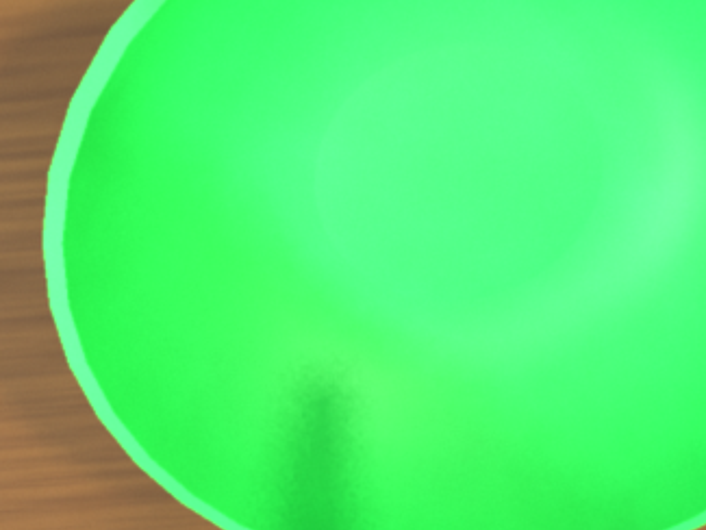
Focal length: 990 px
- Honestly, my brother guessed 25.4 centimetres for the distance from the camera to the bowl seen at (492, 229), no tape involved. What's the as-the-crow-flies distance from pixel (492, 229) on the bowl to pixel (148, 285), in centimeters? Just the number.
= 7
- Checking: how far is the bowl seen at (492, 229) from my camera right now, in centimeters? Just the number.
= 20.3
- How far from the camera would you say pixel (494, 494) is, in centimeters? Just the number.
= 21.1
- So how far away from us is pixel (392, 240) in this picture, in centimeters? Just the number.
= 20.4
